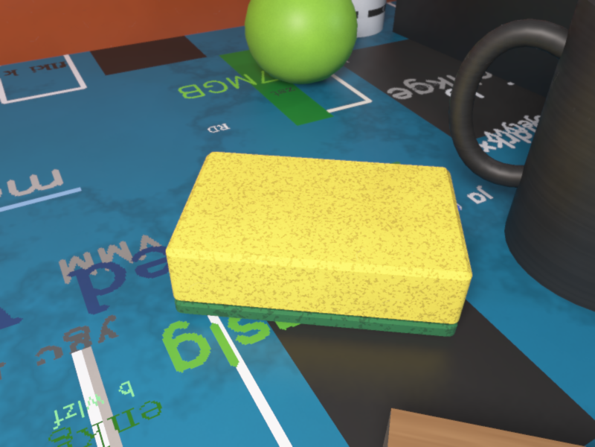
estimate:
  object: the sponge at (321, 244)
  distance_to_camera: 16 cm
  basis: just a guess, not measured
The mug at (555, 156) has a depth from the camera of 19.9 cm.
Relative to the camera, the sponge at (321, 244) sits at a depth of 19 cm.
